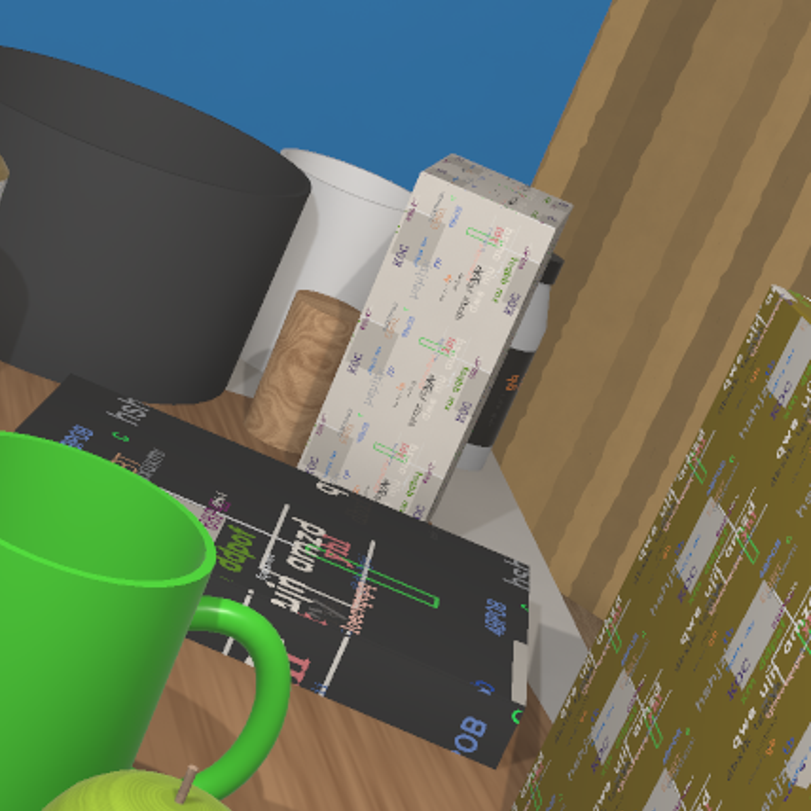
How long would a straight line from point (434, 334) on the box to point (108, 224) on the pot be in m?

In the real scene, point (434, 334) on the box and point (108, 224) on the pot are separated by 0.163 metres, point to point.

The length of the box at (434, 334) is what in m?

The longest visible dimension of the box at (434, 334) is 0.161 metres.

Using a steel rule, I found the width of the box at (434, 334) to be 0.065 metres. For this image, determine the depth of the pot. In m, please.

The pot is at a depth of 0.871 metres.

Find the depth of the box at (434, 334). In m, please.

The distance from the camera to the box at (434, 334) is 0.825 metres.

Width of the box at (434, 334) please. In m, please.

The box at (434, 334) has a width of 0.065 metres.

